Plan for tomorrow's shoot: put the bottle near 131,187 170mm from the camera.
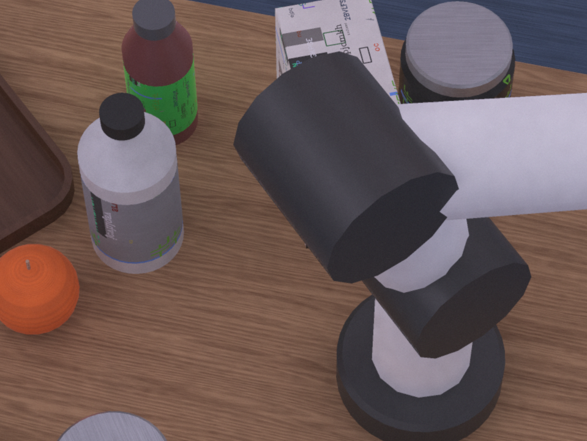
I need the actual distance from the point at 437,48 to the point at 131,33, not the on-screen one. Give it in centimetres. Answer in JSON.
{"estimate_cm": 21.7}
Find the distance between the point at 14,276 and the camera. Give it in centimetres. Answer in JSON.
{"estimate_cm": 152.6}
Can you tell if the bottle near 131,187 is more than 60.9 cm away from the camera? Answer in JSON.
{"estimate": true}
